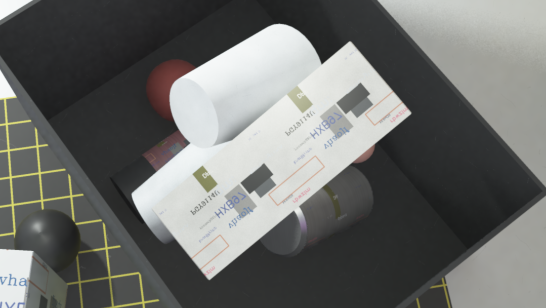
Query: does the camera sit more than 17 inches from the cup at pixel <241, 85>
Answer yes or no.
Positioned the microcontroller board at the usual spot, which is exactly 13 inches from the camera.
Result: yes
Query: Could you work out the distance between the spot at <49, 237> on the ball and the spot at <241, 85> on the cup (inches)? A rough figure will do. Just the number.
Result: 11
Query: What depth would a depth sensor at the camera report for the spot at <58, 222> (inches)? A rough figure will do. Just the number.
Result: 32
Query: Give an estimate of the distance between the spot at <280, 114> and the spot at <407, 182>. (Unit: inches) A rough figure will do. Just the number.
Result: 12
